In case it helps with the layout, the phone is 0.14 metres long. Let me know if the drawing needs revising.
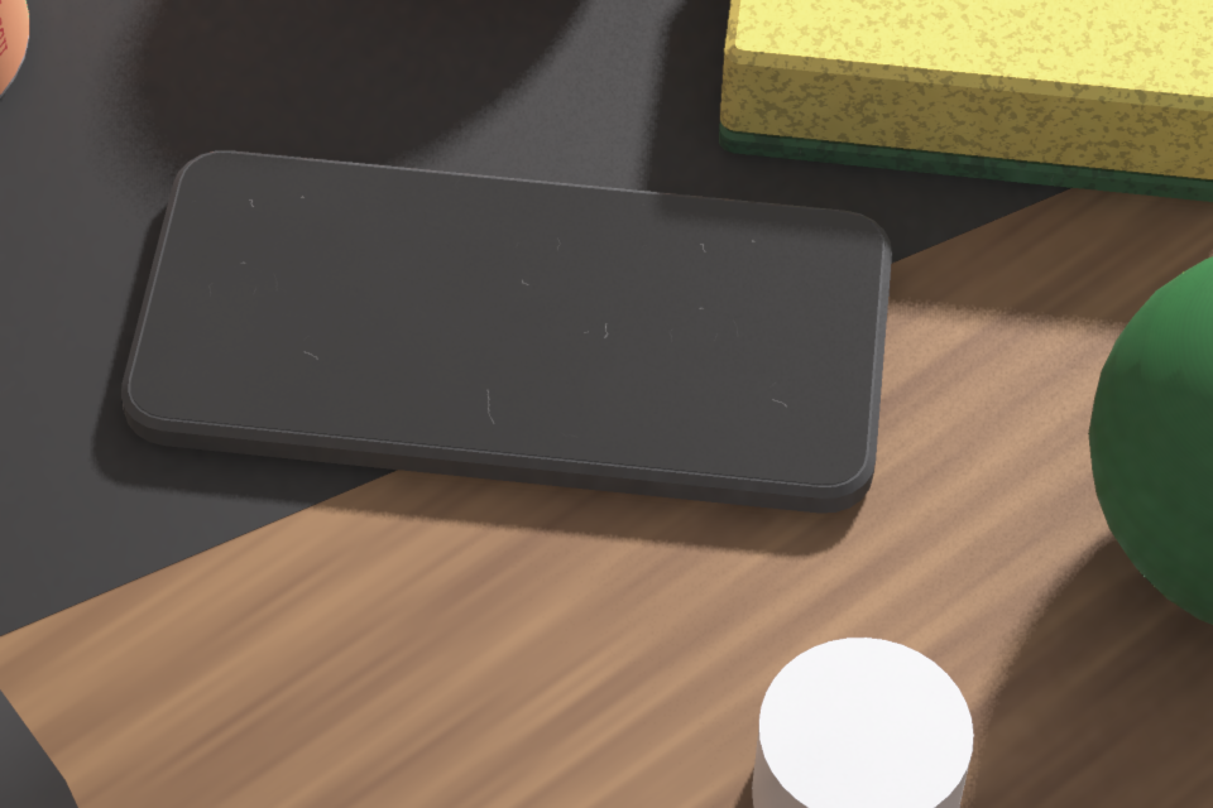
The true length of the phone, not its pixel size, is 0.14 metres.
